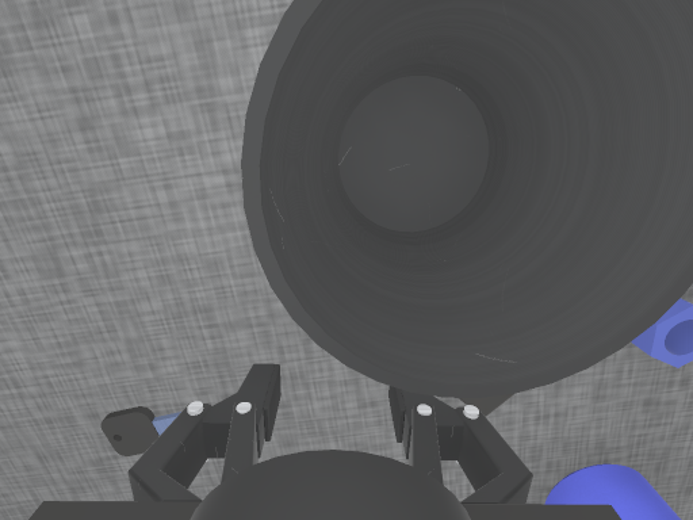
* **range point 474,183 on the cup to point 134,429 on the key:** 18.6cm
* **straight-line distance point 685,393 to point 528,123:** 16.5cm
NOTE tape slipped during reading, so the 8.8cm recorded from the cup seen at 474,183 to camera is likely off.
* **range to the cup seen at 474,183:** 13.3cm
